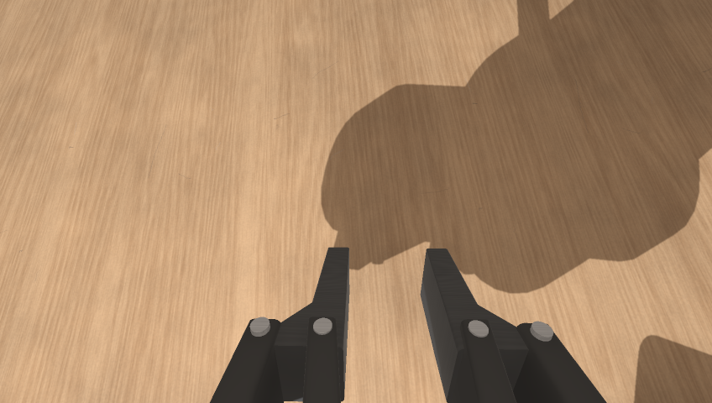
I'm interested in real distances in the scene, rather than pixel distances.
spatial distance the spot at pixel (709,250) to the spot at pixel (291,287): 0.165 metres
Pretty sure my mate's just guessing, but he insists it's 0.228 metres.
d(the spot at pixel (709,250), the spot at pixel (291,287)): 0.165 metres
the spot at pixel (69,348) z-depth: 0.124 metres
